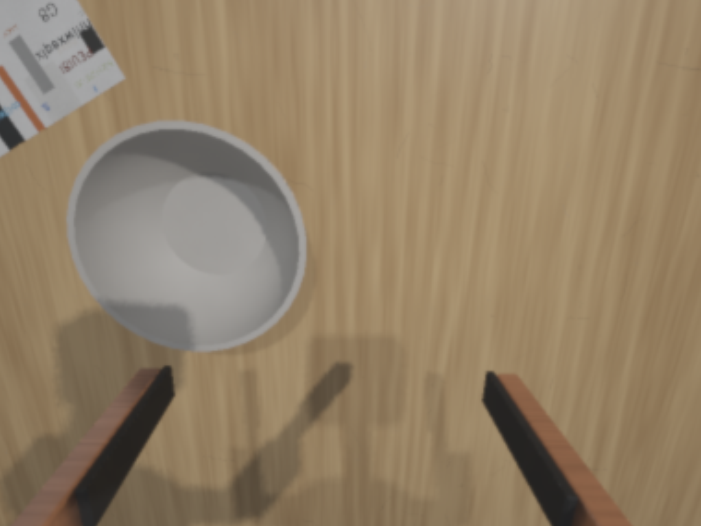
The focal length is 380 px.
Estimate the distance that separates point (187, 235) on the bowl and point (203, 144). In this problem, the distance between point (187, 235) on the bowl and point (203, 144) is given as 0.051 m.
0.051 m.
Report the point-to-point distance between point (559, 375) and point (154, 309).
Roughly 0.222 m.
